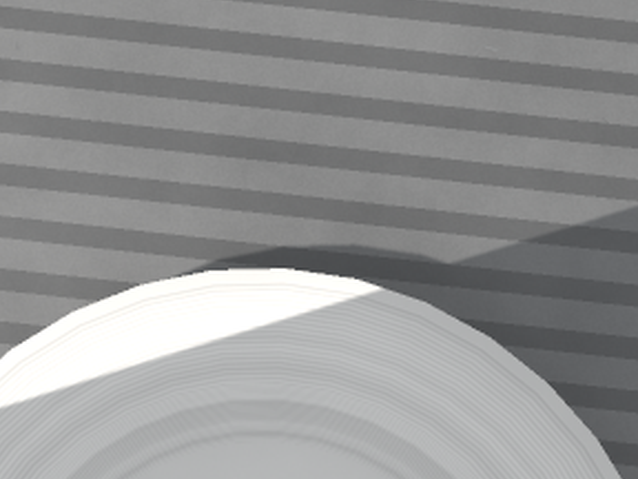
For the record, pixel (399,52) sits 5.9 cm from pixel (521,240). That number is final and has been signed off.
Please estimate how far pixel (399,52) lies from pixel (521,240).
5.9 cm
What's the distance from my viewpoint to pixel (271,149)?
31.3 cm
